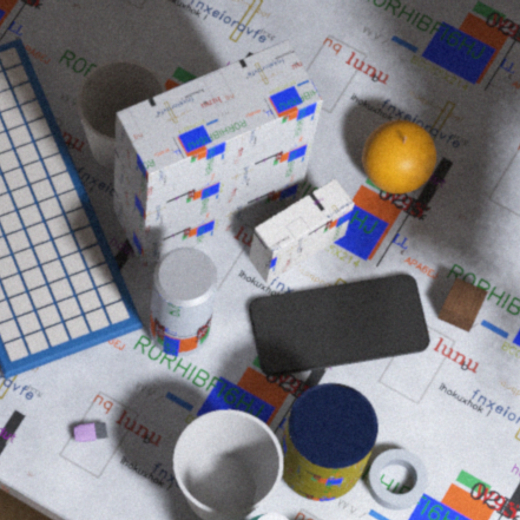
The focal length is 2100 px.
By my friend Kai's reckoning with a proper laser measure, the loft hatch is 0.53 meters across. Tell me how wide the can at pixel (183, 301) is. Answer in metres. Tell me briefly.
Maybe 0.05 meters.
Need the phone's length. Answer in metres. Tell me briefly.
That's around 0.15 meters.
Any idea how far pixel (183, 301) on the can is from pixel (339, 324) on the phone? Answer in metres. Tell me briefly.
It's about 0.19 meters.
